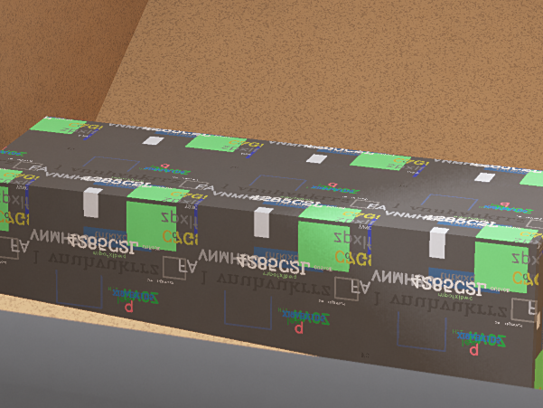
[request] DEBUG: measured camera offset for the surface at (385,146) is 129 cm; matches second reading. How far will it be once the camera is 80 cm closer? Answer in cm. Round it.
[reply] 49 cm
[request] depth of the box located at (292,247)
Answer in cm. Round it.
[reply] 108 cm
